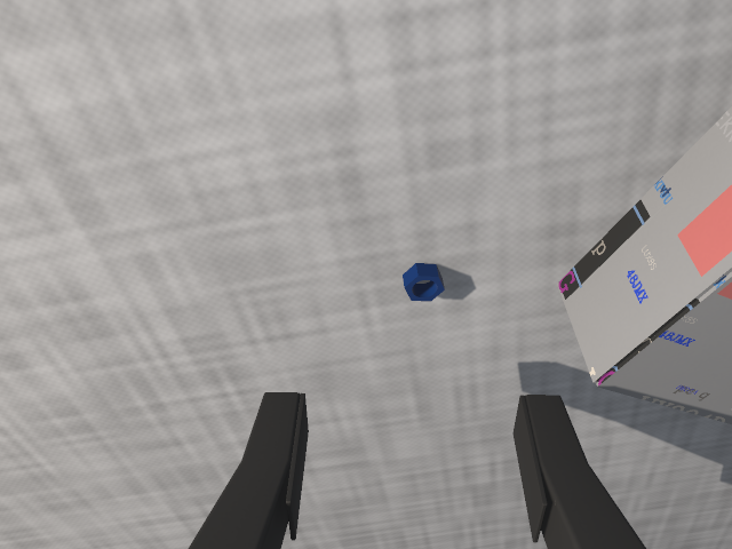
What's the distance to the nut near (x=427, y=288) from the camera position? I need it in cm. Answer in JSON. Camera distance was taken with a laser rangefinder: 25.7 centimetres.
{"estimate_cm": 25.7}
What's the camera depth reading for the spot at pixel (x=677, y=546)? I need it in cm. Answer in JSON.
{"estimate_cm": 46.9}
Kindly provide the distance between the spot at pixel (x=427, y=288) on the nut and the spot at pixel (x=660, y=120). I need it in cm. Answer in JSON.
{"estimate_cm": 9.9}
